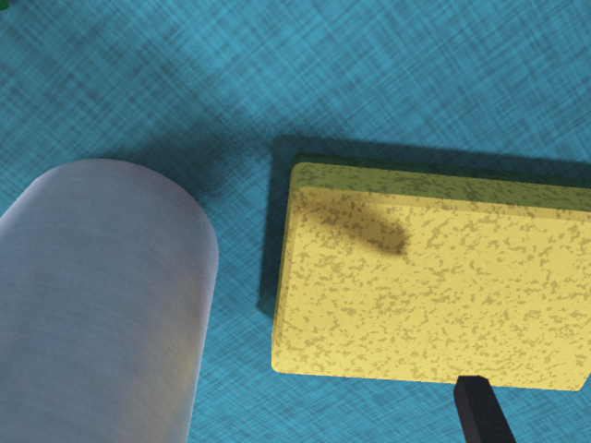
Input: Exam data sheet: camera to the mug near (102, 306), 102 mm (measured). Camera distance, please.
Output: According to the information above, 102 mm.
